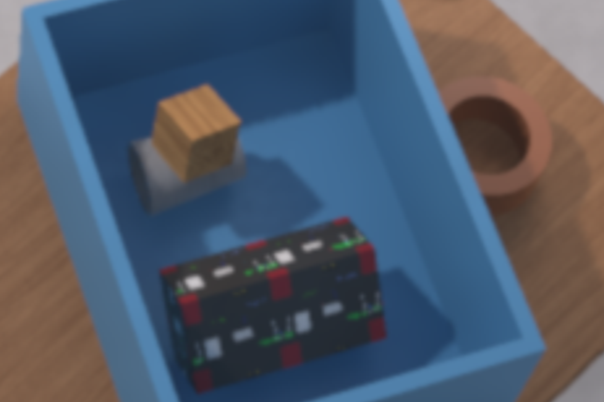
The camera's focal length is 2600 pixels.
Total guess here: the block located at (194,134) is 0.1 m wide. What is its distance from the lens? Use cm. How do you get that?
Real span ≈ 7.1 cm
Opposite edges: (157, 148), (235, 117)
Span in pixels = sqrt((235 - 157)^2 + (148 - 117)^2) = 84 px
Distance from the camera = focal length * real span / span in pixels = 2600 * 7.1 / 84 = 219.8 cm
